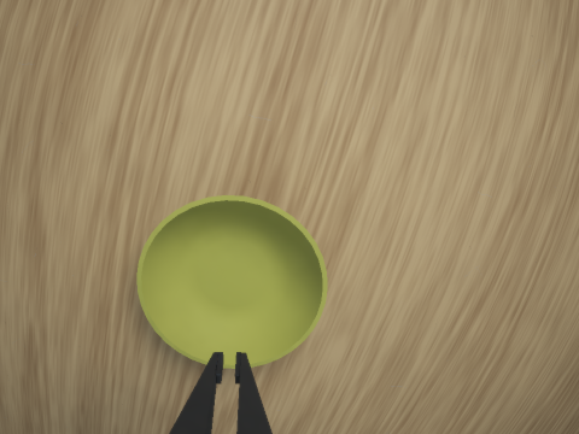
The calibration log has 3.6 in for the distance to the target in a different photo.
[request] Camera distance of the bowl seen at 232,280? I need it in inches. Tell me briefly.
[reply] Estimated at 10.1 in.
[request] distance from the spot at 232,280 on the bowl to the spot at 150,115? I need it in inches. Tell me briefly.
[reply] Around 4.8 in, point to point.
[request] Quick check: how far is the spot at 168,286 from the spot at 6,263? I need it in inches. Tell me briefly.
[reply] It's about 5.5 in.
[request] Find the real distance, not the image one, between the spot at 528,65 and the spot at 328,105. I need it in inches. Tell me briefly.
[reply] About 6.4 in, straight-line.
